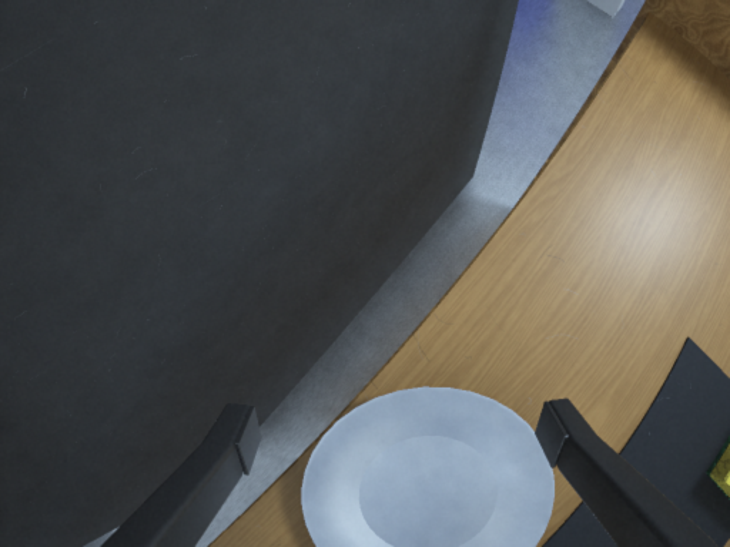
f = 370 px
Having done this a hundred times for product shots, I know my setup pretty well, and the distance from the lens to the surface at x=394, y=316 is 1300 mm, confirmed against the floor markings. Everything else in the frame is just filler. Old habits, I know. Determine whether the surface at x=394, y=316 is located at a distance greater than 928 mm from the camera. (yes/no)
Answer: yes
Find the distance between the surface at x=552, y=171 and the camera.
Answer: That's 305 mm.
